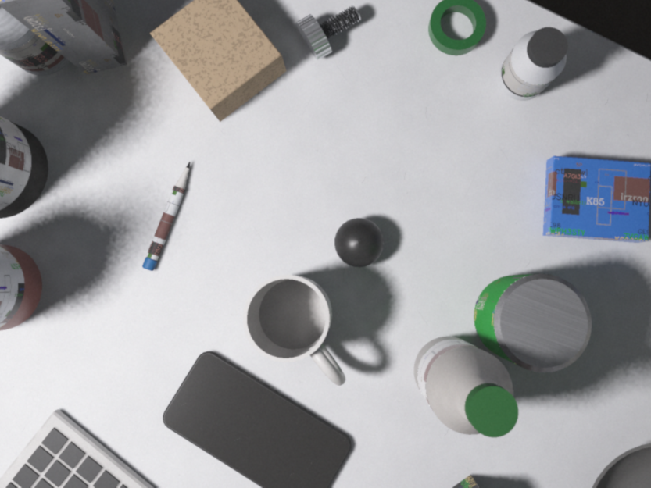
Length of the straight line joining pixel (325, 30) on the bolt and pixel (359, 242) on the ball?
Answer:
19.2 cm
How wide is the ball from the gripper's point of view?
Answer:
4.1 cm
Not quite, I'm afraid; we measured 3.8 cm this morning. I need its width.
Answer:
3.8 cm
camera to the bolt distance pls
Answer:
67.4 cm
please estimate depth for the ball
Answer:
63.8 cm
